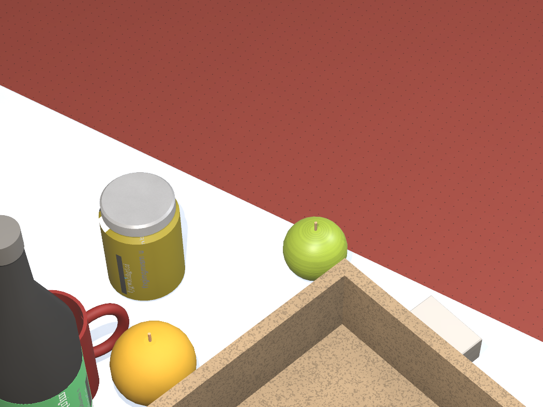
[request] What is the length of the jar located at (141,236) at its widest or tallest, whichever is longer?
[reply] 12 centimetres
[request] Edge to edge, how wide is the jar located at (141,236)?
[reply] 6.9 centimetres
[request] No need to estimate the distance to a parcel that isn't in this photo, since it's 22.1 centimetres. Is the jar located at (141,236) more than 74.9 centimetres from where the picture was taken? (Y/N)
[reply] Y
